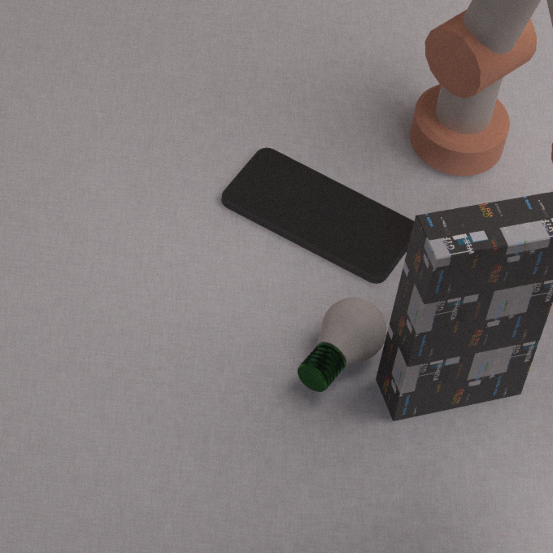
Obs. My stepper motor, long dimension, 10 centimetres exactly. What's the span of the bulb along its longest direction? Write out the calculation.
Distance ≈ 137.4 cm
Endpoints: (322, 391), (368, 301)
Apparent size = √((368 - 322)² + (391 - 301)²) = 101 px
Focal length ≈ 1930 px
True size = distance × apparent size / focal length = 137.4 × 101 / 1930 = 7.2 cm
